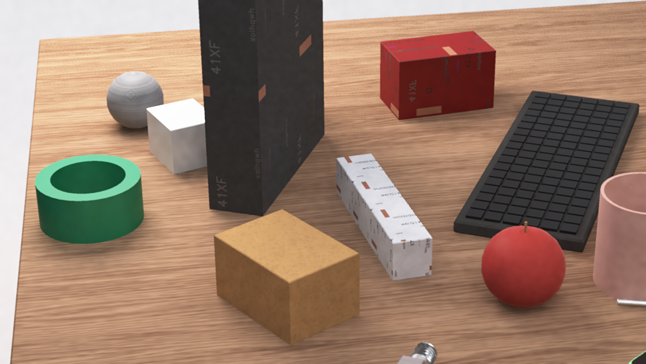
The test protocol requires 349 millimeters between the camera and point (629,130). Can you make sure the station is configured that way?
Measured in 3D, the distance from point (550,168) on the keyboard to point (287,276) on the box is 410 millimeters.
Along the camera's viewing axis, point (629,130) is 1561 millimeters out.
